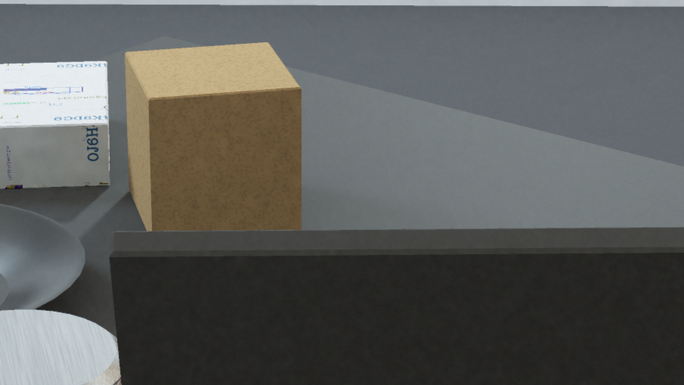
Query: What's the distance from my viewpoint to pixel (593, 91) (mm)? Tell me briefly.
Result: The distance from the camera to pixel (593, 91) is 3791 millimetres.
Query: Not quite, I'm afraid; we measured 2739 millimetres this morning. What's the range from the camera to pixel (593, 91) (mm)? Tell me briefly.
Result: The camera depth at pixel (593, 91) is 2739 millimetres.
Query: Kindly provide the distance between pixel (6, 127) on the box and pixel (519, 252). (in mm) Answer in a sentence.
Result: As the crow flies, pixel (6, 127) on the box to pixel (519, 252) is 396 millimetres.
